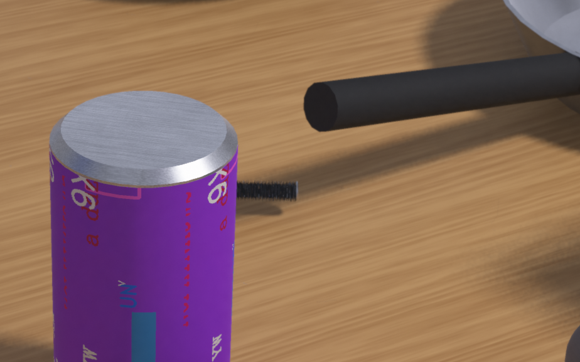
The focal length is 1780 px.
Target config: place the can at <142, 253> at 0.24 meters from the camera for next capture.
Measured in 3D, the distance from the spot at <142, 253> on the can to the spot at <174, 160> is 0.034 meters.
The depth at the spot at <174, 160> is 0.603 meters.
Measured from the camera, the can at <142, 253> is 0.608 meters away.
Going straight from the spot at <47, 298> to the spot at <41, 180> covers 0.1 meters.
